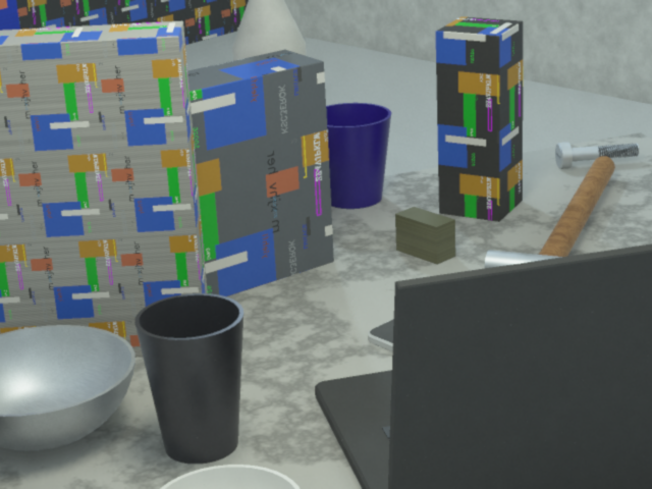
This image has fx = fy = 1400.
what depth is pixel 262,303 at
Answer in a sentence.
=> Pixel 262,303 sits 130.5 centimeters from the camera.
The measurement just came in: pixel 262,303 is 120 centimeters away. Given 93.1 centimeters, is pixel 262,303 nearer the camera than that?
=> No
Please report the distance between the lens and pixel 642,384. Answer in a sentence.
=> Pixel 642,384 sits 83.7 centimeters from the camera.
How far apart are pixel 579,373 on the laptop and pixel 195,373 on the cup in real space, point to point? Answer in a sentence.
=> Between pixel 579,373 on the laptop and pixel 195,373 on the cup, the distance is 25.7 centimeters.
